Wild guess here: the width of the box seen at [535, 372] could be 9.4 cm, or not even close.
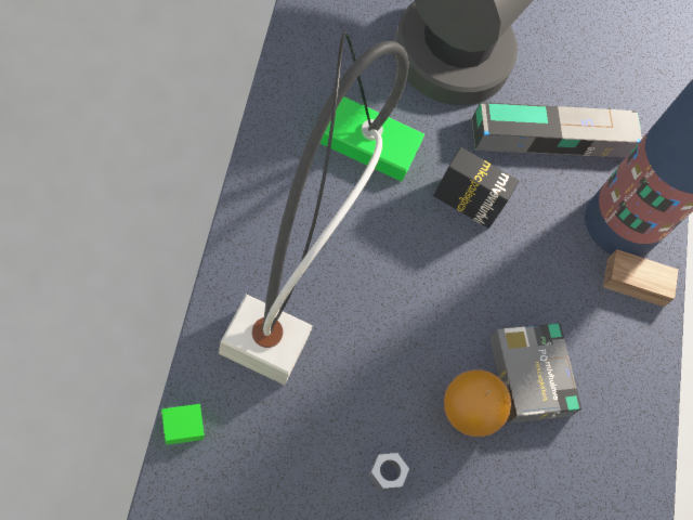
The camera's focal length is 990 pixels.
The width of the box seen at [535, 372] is 7.3 cm.
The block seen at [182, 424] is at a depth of 92.8 cm.
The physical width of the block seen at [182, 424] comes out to 3.5 cm.
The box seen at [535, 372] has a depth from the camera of 99.7 cm.
